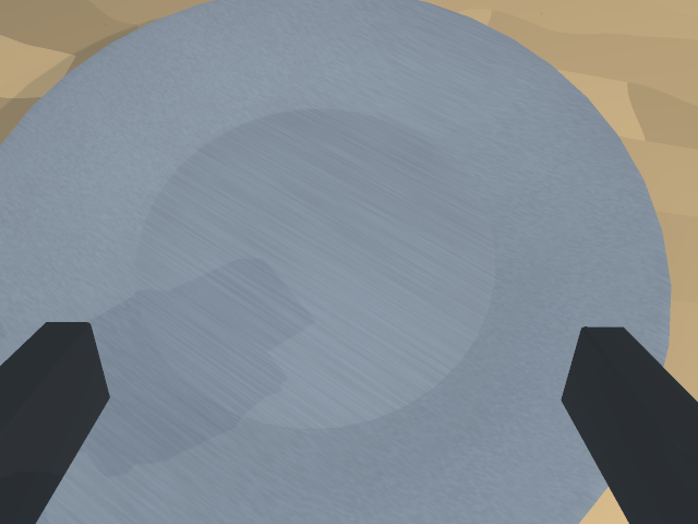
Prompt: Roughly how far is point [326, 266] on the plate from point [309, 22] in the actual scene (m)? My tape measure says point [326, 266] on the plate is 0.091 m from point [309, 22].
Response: 0.091 m

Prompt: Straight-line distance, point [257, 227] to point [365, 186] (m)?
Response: 0.037 m

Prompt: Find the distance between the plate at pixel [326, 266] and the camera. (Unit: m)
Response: 0.149 m

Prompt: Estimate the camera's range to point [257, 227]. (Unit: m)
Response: 0.154 m

